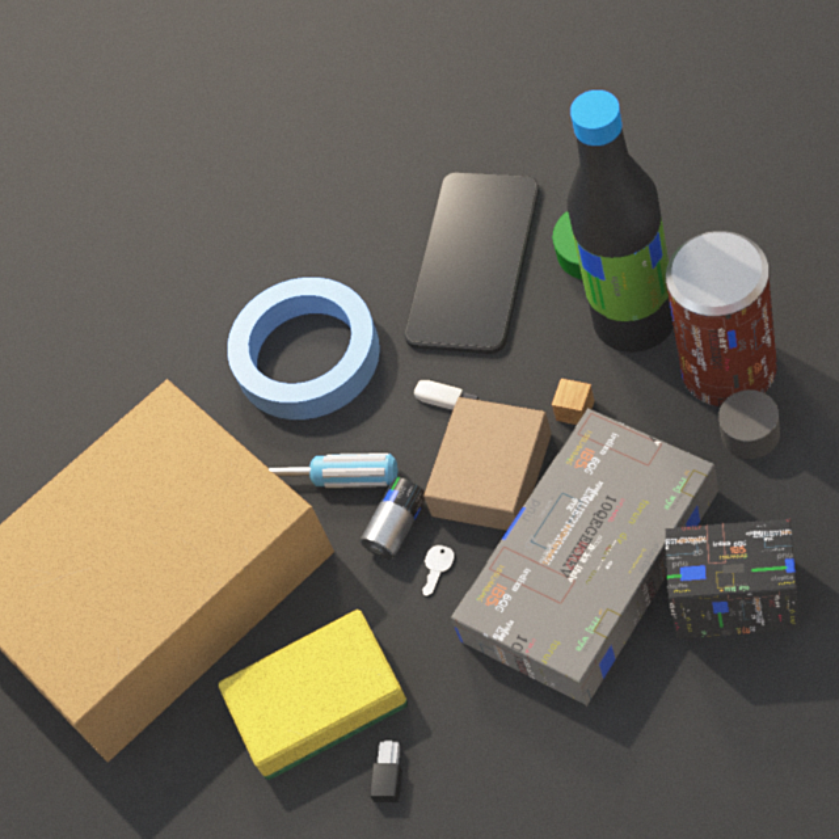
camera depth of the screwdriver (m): 1.4
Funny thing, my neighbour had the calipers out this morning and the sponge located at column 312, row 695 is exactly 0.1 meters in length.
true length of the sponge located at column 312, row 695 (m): 0.1
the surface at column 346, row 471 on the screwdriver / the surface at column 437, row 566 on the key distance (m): 0.1
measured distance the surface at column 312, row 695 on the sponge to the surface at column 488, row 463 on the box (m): 0.2
